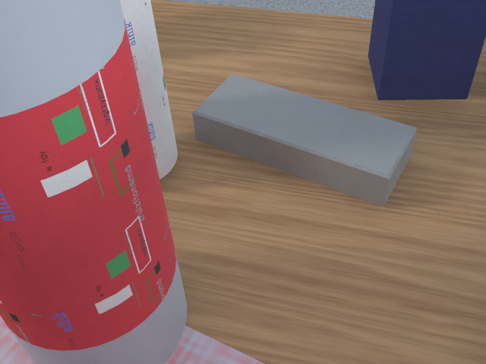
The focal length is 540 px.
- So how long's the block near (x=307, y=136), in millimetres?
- 127 millimeters
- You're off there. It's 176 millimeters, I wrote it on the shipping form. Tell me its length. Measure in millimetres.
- 176 millimeters
